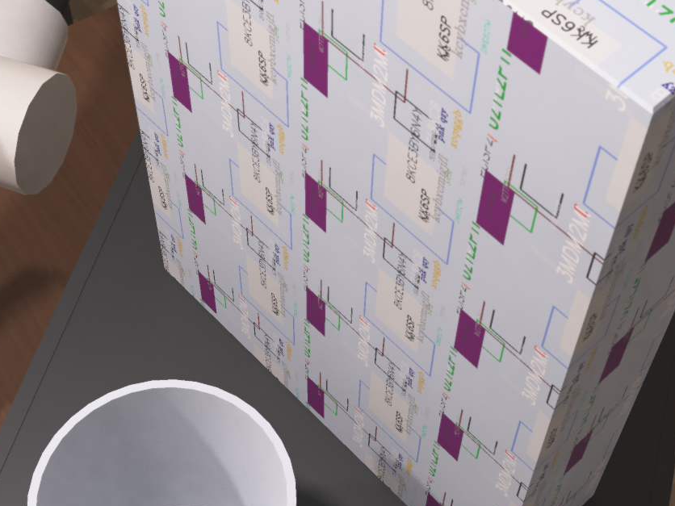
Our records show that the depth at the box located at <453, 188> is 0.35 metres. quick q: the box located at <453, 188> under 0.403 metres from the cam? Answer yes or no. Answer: Yes.
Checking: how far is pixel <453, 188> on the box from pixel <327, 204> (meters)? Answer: 0.074
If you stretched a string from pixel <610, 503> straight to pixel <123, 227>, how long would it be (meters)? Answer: 0.243
